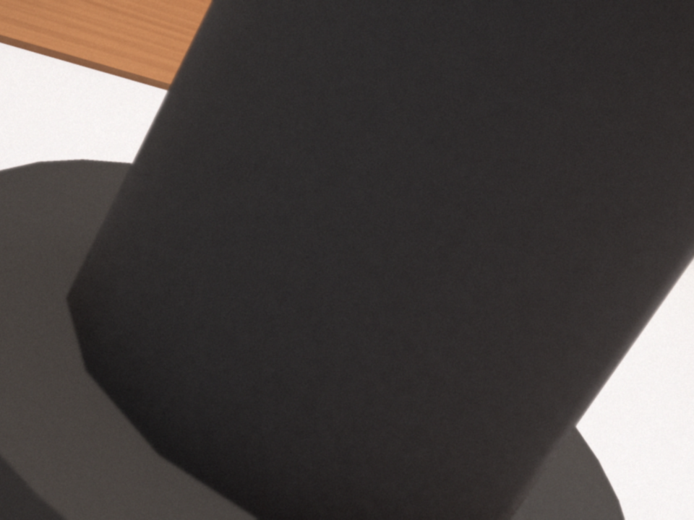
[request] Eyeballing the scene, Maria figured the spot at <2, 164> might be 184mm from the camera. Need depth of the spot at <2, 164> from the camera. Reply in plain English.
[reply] The range from the camera to the spot at <2, 164> is 254mm.
